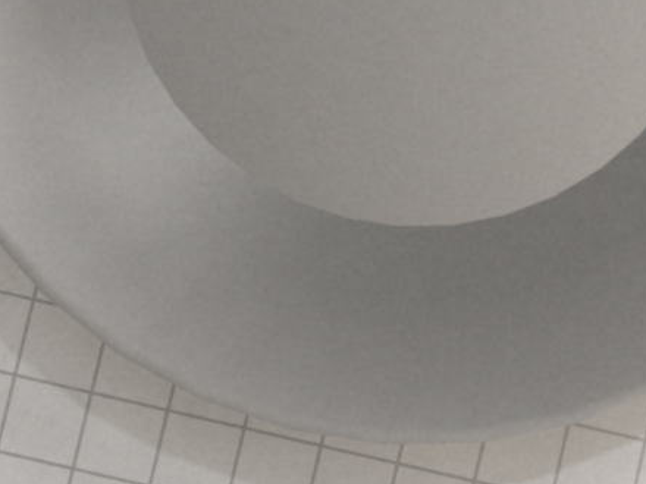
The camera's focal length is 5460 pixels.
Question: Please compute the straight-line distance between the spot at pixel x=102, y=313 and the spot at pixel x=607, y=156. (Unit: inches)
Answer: approx. 3.9 inches

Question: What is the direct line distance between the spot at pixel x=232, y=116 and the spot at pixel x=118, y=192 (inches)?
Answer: approx. 1.1 inches

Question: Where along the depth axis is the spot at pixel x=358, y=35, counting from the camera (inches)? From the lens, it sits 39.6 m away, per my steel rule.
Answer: That 39.6 m doesn't fit this picture. I'd estimate 39.6 inches.

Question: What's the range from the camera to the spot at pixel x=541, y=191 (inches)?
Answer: approx. 39.4 inches

